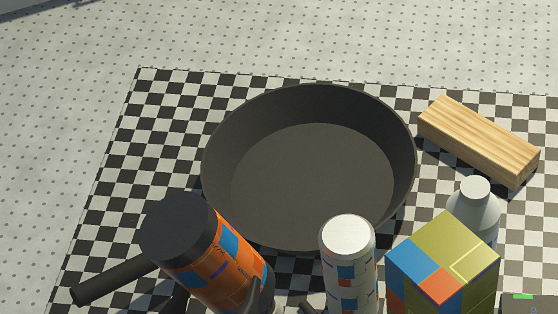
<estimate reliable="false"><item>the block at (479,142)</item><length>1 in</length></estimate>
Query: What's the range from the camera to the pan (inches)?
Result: 42.3 in.
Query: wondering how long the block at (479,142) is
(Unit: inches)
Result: 5.7 in.
